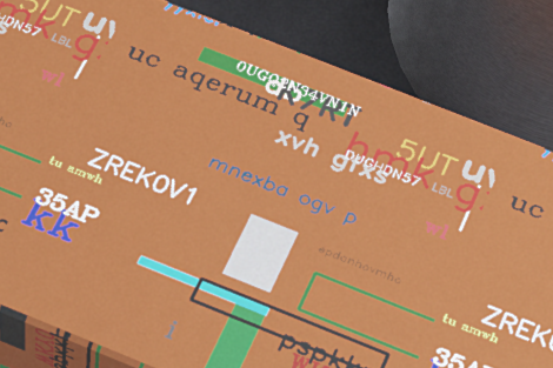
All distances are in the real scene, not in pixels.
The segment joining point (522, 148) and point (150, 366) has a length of 6.9 cm.
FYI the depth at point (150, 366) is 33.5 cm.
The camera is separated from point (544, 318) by 34.5 cm.
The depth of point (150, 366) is 33.5 cm.
